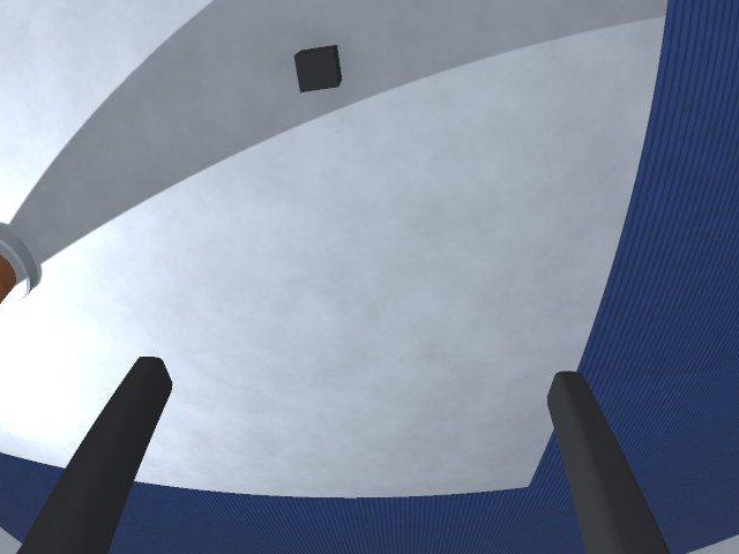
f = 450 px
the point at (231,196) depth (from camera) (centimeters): 38
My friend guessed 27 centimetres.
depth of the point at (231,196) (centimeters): 38
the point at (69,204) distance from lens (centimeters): 38
